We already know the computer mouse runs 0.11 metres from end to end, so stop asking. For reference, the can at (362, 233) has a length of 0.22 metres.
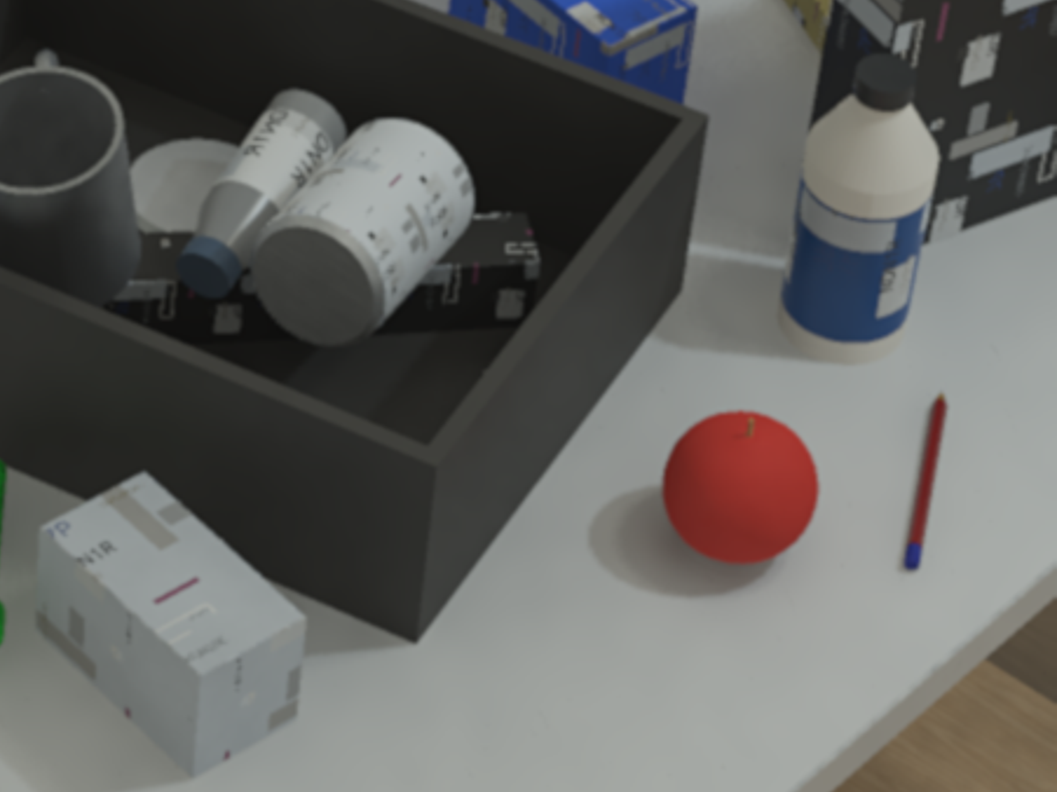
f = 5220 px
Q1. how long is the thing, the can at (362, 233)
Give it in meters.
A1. The overall length of the can at (362, 233) works out to 0.22 metres.

